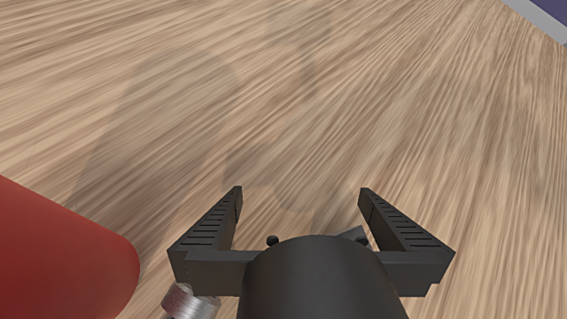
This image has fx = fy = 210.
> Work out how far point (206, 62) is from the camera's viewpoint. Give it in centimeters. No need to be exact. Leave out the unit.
21
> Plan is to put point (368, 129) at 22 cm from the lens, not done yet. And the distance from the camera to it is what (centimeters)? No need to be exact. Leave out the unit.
23
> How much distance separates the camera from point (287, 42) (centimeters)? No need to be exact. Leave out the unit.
25
